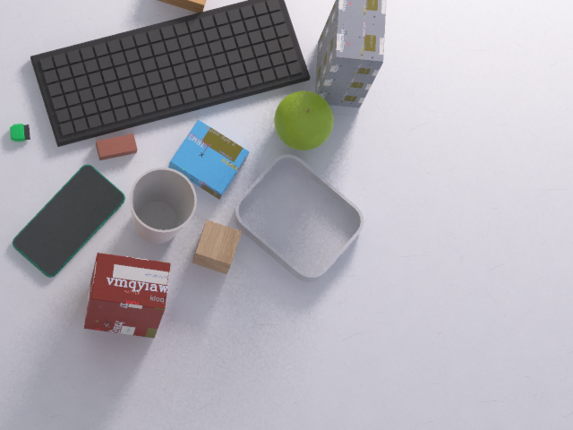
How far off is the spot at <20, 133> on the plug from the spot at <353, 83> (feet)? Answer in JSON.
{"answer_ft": 1.5}
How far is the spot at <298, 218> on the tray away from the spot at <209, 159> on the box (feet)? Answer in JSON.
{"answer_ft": 0.5}
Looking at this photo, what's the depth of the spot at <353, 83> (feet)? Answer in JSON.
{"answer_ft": 10.9}
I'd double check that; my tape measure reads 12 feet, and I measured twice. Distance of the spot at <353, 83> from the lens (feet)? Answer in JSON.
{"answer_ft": 12}
